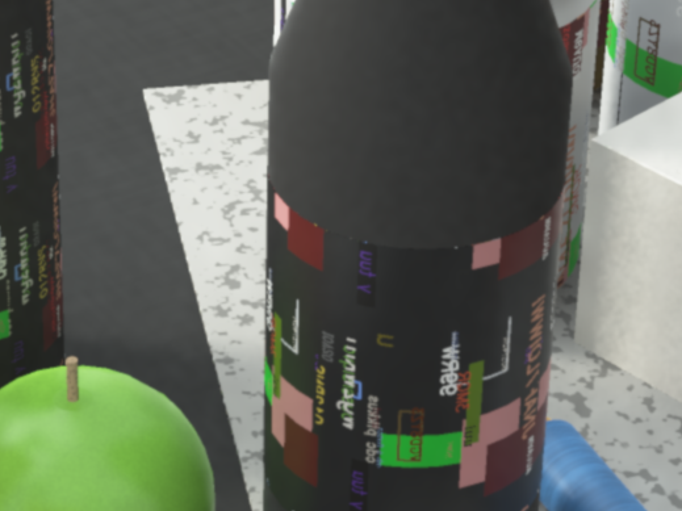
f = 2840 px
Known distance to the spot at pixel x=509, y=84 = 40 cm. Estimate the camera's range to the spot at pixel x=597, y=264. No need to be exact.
53 cm.
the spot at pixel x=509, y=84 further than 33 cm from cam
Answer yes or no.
Yes.
